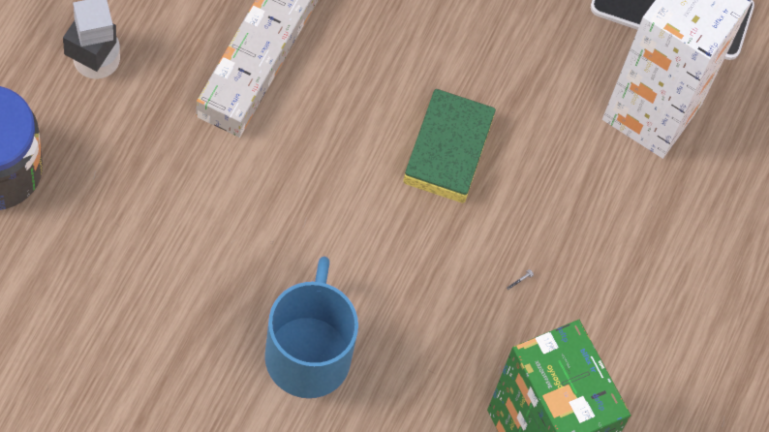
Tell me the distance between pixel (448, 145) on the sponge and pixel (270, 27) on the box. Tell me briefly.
0.6 feet or so.
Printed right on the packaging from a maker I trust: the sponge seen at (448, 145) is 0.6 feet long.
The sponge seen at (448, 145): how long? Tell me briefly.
Based on your figure, 0.6 feet.
